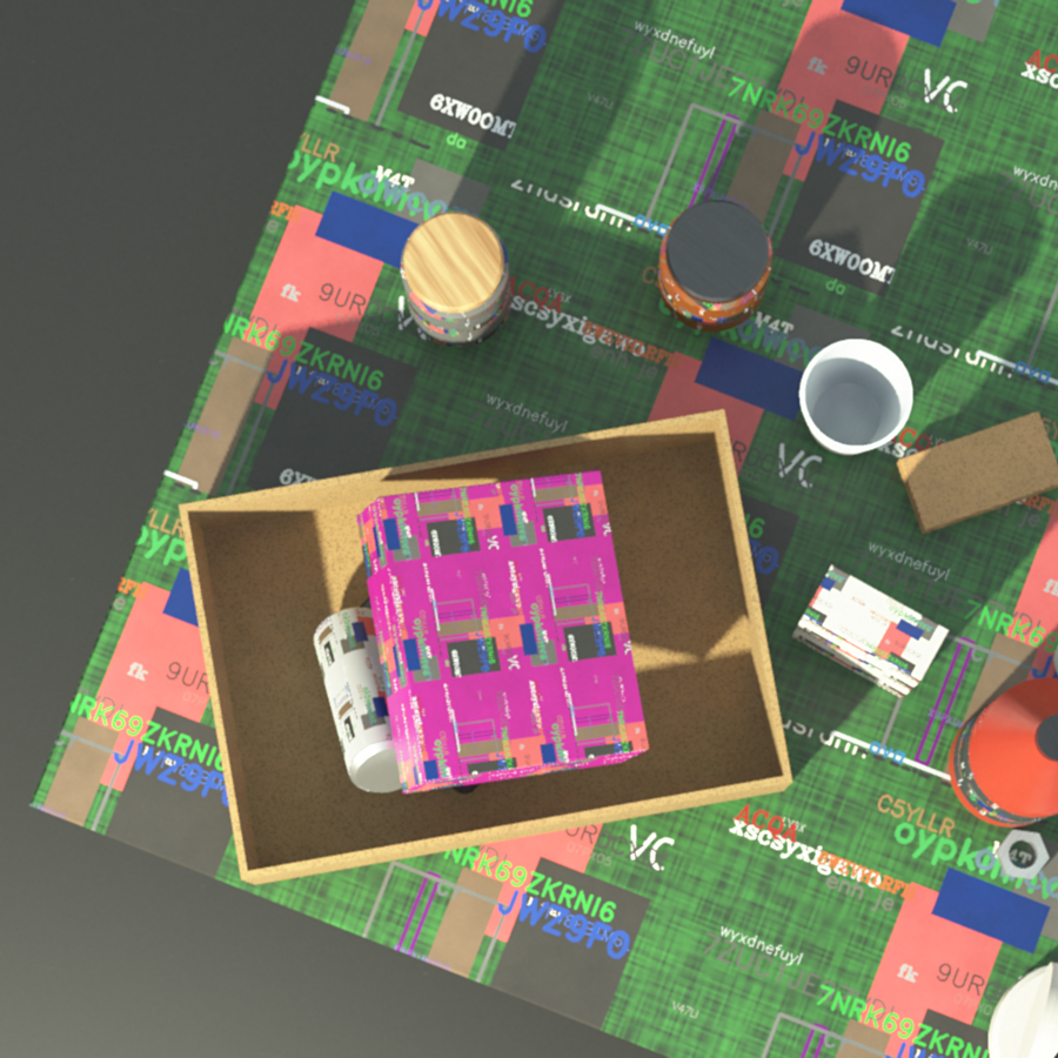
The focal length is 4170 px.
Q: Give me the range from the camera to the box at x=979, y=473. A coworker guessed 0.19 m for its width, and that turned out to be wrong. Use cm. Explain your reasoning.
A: Real span ~ 5.6 cm
Edges: (967, 435), (993, 509)
Span in pixels = sqrt((993 - 967)**2 + (509 - 435)**2) = 78 px
Depth = focal length * real span / span in pixels = 4170 * 5.6 / 78 = 299.4 cm
